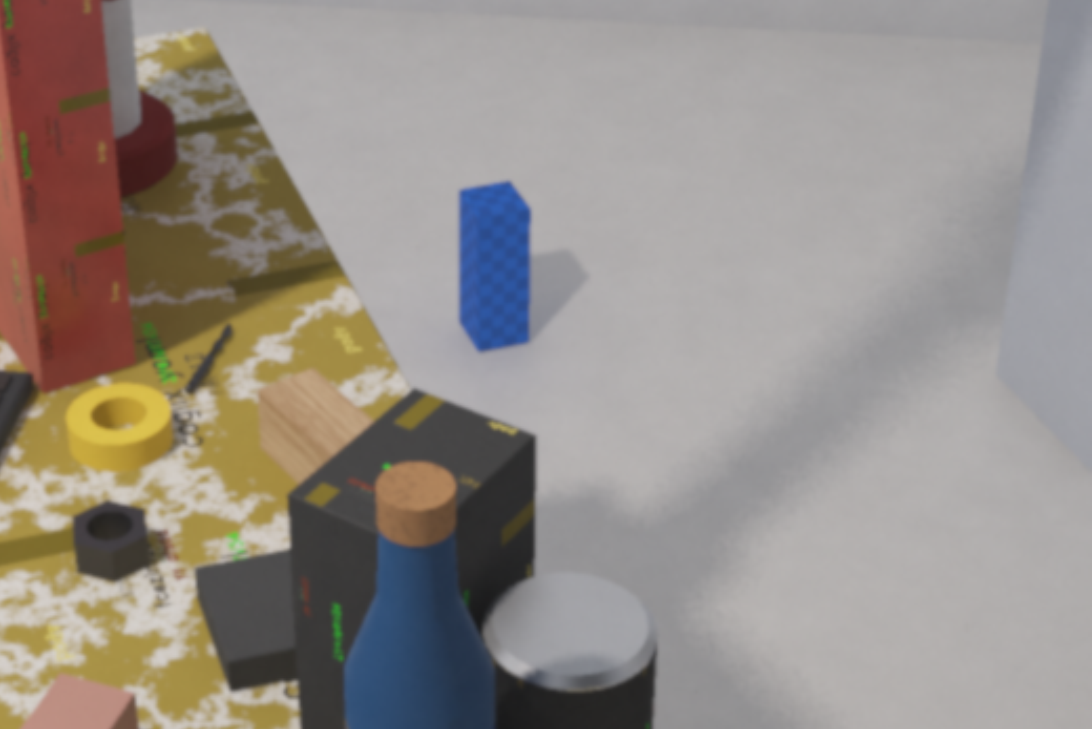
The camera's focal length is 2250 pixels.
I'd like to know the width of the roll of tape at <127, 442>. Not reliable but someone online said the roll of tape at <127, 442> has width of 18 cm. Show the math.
Depth ≈ 125.6 cm
Edge pixels: (68, 428), (171, 428)
Size in pixels = 171 - 68 = 103 px
Actual size = depth × size in pixels / focal length = 125.6 × 103 / 2250 = 5.7 cm
